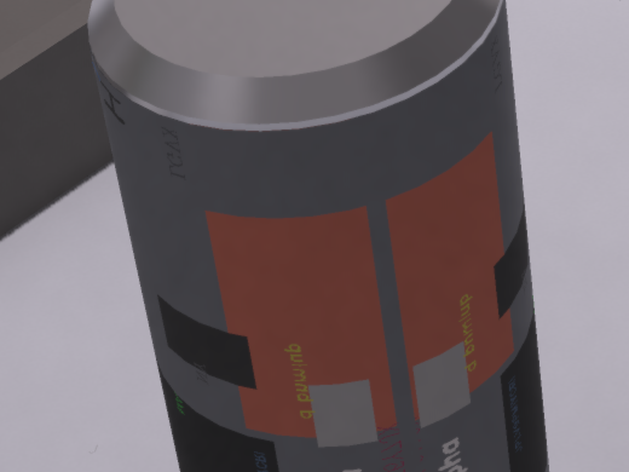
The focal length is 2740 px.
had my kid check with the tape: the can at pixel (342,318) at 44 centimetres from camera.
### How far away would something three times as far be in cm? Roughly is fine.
132

